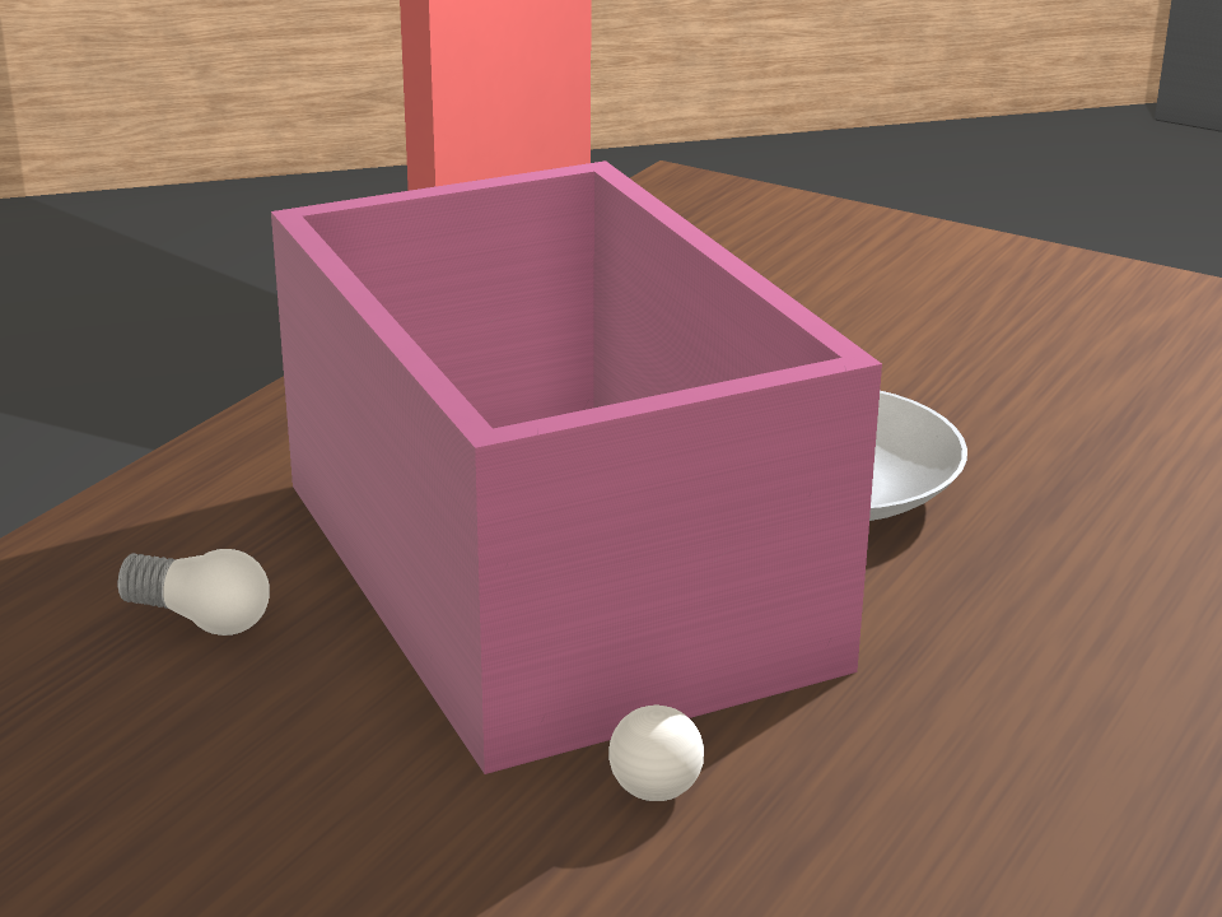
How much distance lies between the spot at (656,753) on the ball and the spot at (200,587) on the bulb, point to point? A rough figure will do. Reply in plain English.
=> Going straight from the spot at (656,753) on the ball to the spot at (200,587) on the bulb covers 26 centimeters.
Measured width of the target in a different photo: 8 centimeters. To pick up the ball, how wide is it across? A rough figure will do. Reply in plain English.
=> Measured across, the ball comes to 4 centimeters.
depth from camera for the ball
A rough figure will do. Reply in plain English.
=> The camera sees the ball at a depth of 86 centimeters.
